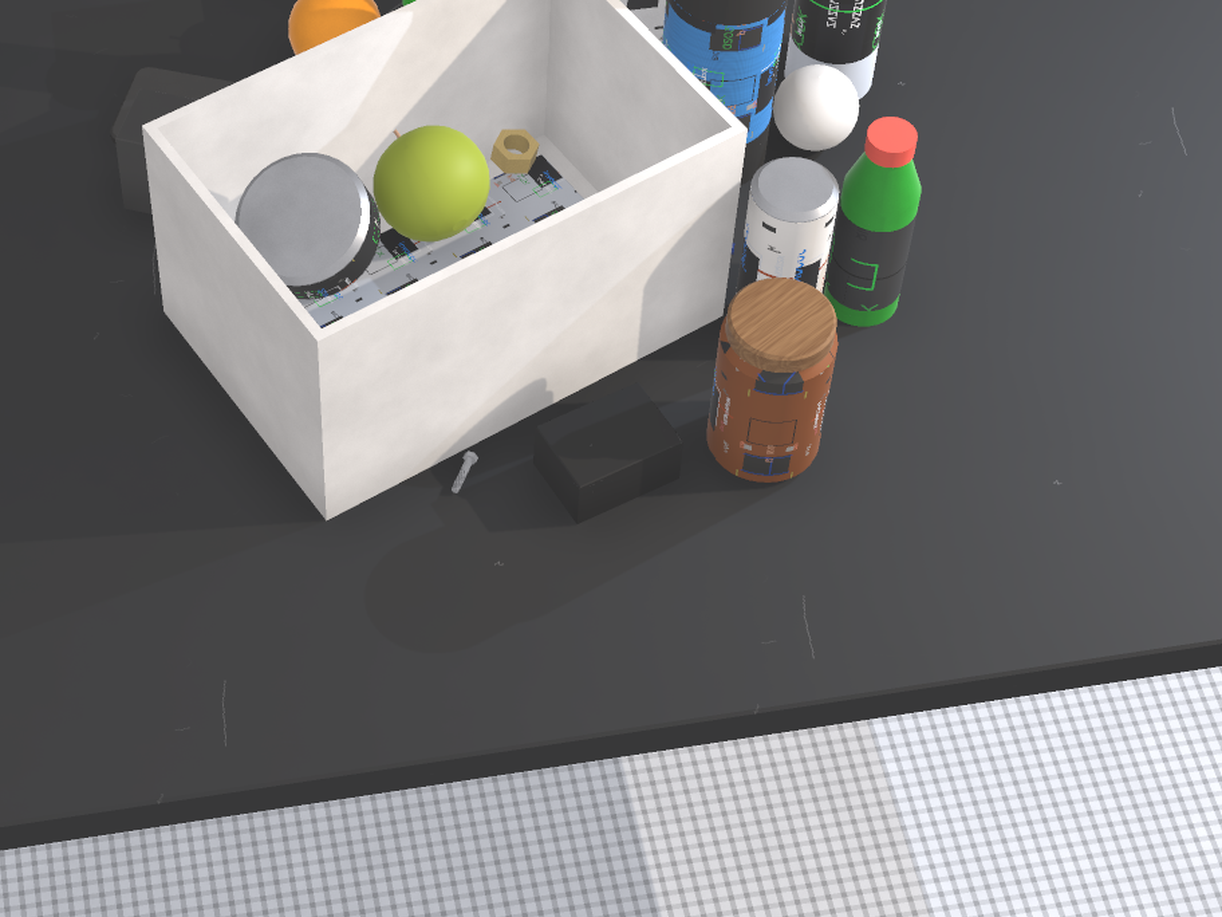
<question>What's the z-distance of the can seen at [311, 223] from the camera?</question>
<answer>1.66 m</answer>
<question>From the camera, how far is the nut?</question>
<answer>1.75 m</answer>
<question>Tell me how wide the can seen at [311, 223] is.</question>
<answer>0.07 m</answer>
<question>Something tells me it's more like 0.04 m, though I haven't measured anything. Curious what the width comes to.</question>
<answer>0.07 m</answer>
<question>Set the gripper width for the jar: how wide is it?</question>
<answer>0.07 m</answer>
